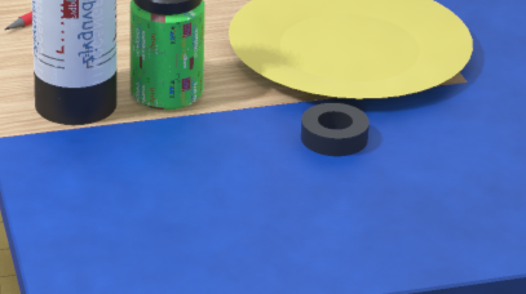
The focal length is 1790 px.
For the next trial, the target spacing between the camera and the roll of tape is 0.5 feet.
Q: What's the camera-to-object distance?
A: 5.2 feet
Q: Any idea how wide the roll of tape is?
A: 0.2 feet
